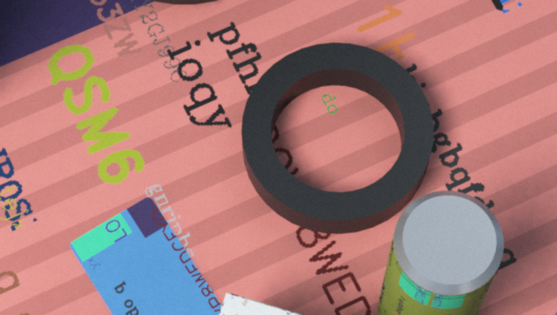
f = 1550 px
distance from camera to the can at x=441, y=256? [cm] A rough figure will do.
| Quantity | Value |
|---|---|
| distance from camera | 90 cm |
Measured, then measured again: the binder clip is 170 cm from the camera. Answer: 90 cm
